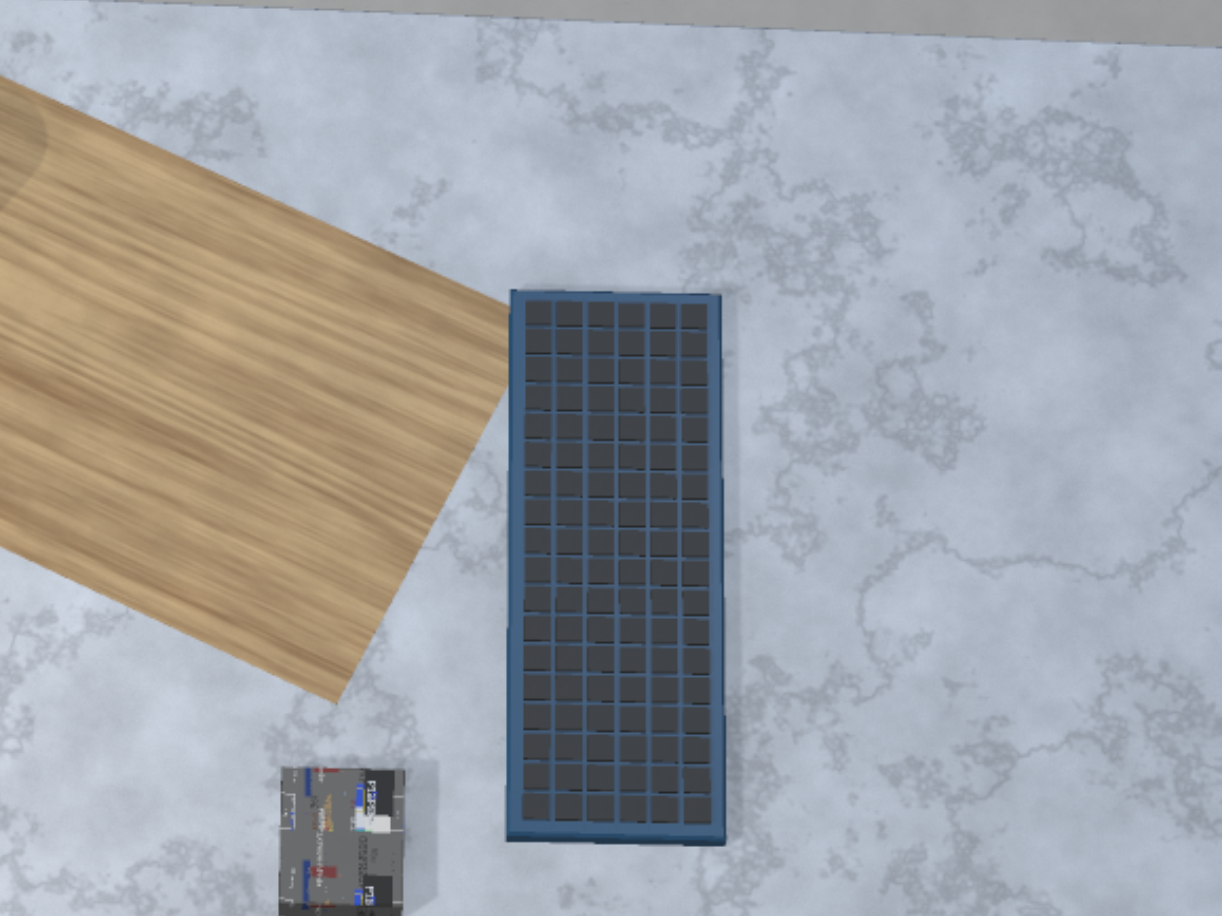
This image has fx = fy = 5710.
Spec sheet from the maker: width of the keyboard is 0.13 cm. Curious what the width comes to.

I think there's been a mix-up: it looks like 0.13 meters, not 0.13 cm.

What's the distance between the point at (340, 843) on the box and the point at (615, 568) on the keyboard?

0.25 meters

